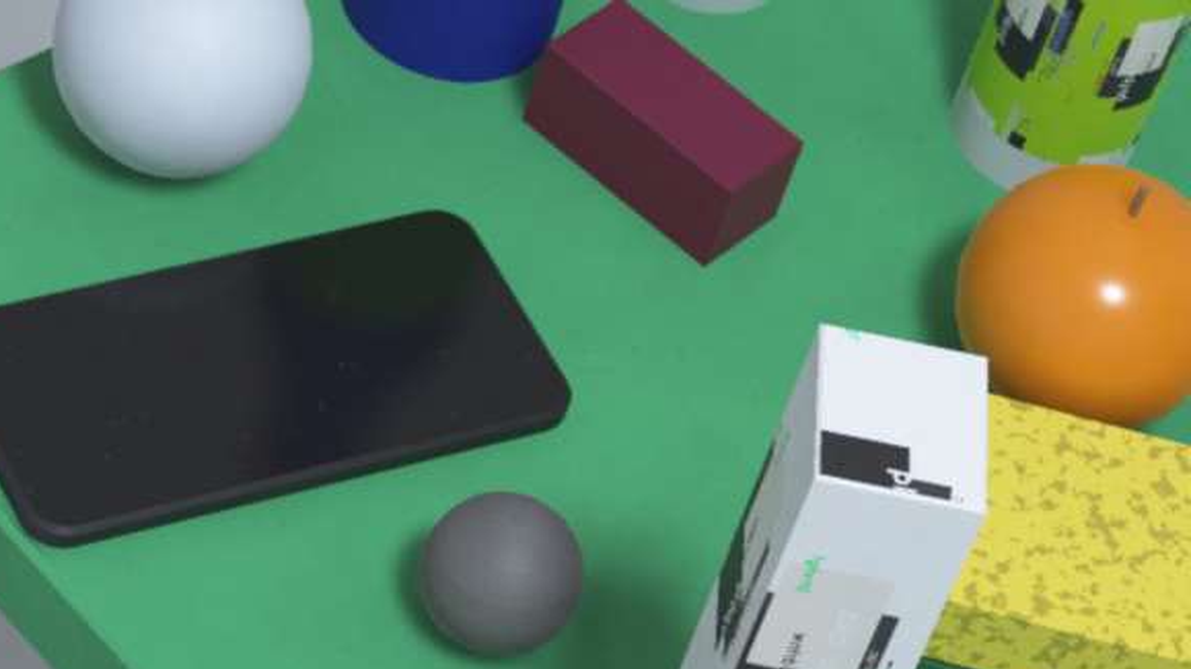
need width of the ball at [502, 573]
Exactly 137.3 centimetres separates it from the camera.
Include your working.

Depth ≈ 137.3 cm (your figure)
Opposite edges: (420, 574), (583, 574)
Size in pixels = 583 − 420 = 163 px
Focal length ≈ 5220 px
True size = depth × size in pixels / focal length = 137.3 × 163 / 5220 = 4.3 cm
